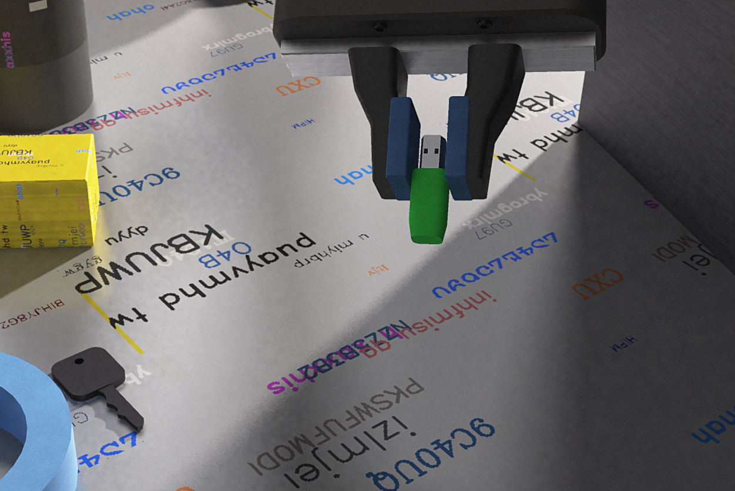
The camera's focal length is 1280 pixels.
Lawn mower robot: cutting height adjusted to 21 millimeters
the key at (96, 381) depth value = 531 millimeters
